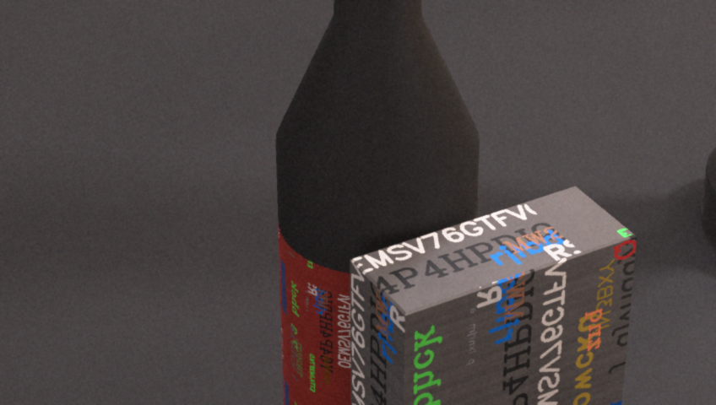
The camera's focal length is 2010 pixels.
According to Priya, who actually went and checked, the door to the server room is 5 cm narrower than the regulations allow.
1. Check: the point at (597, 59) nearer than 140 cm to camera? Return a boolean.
true
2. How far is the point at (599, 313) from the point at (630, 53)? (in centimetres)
approximately 47 cm
